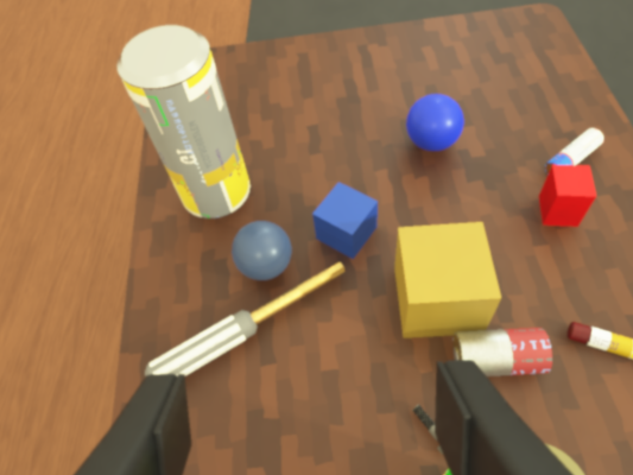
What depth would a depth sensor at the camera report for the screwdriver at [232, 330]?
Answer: 325 millimeters
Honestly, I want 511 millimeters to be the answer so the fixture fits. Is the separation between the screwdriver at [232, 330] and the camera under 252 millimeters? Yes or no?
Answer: no
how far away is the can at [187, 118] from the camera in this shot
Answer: 305 millimeters
